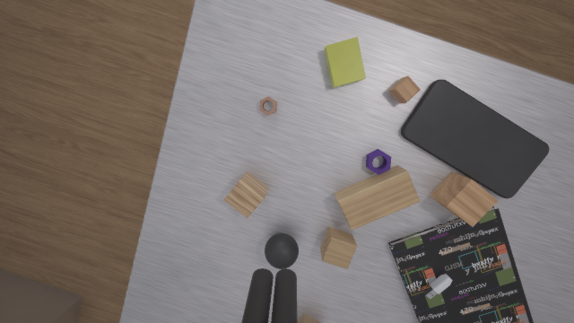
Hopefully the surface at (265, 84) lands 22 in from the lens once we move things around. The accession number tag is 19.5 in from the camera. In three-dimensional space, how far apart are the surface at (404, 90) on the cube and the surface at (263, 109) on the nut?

6.3 in

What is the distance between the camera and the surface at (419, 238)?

13.1 in

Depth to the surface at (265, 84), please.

12.4 in

